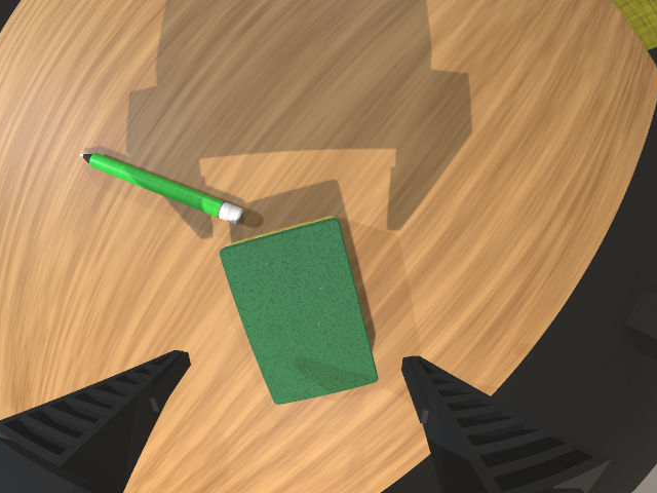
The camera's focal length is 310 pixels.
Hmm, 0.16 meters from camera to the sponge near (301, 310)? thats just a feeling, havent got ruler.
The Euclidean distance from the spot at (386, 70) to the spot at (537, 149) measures 0.11 meters.
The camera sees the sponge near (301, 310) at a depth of 0.15 meters.
